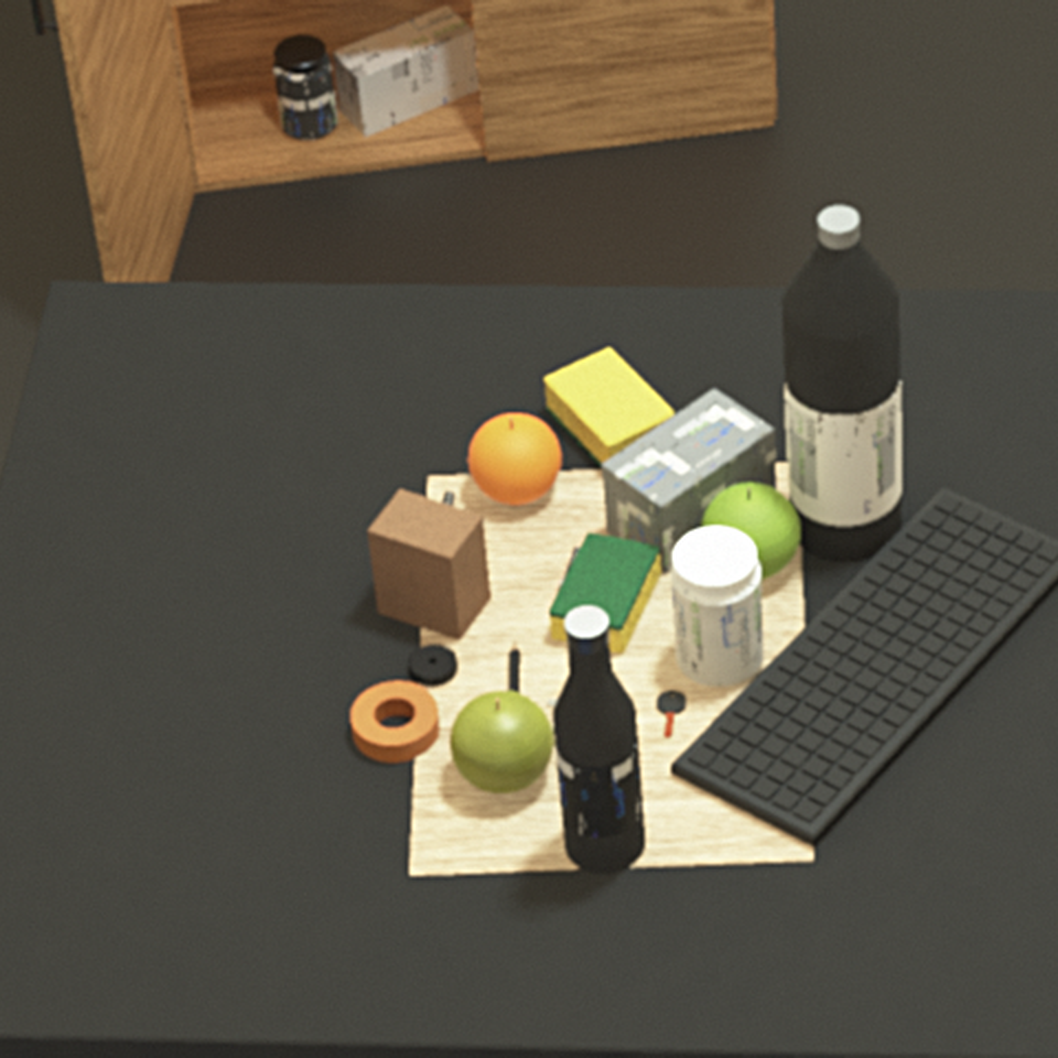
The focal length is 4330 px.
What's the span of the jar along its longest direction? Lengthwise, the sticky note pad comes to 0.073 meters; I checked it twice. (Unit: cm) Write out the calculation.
Depth: about 323.6 cm
Edges: (712, 527), (722, 686)
Span in the image = sqrt((722 - 712)^2 + (686 - 527)^2) = 159 px
Physical span = depth * span in the image / focal length = 323.6 * 159 / 4330 = 11.9 cm
